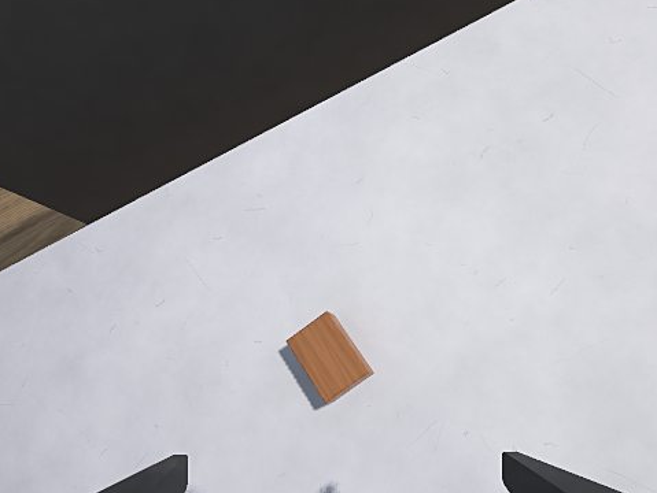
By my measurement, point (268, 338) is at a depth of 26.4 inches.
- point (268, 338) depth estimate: 26.4 inches.
